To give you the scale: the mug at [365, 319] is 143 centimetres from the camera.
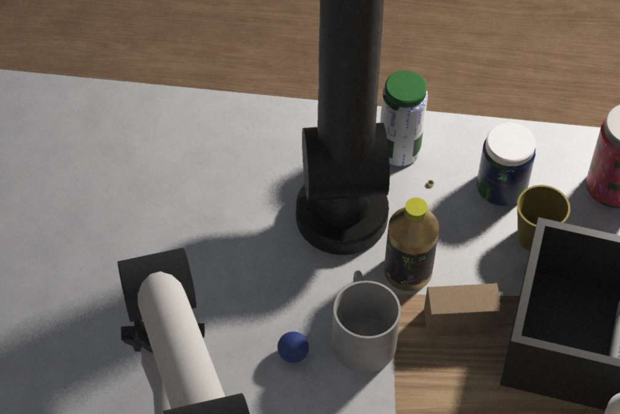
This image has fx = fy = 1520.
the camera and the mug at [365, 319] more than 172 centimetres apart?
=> no
